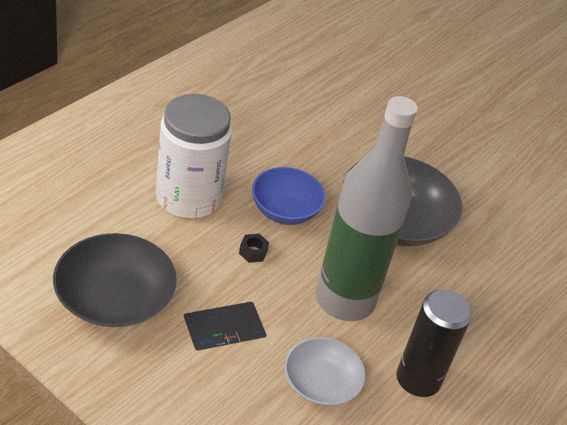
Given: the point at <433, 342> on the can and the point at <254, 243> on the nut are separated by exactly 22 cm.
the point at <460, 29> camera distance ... 124 cm.
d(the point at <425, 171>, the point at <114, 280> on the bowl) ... 34 cm.
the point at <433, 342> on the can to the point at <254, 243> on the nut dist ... 22 cm.
